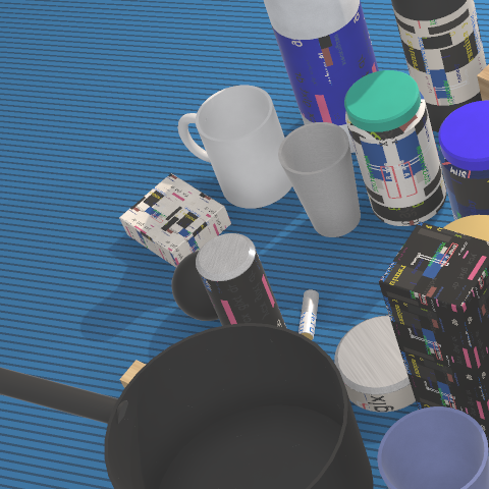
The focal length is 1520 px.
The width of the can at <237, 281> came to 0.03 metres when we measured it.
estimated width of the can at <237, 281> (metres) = 0.03
